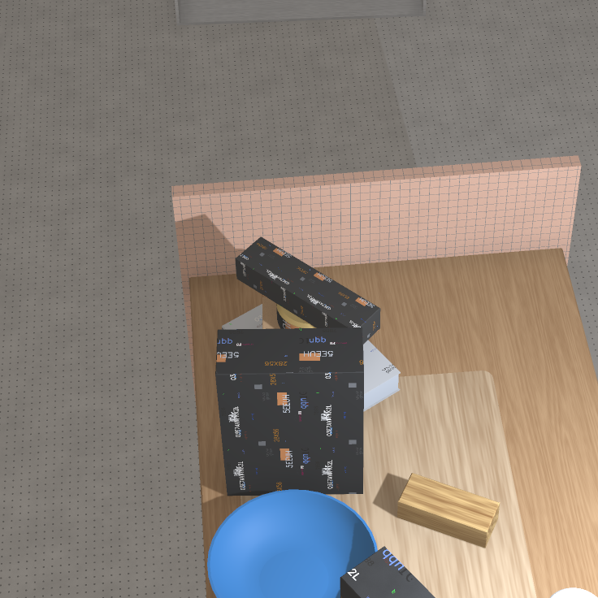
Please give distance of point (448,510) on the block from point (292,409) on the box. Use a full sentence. Taking depth into account, point (448,510) on the block and point (292,409) on the box are 0.7 feet apart.
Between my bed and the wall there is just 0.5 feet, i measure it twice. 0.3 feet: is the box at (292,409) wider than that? yes
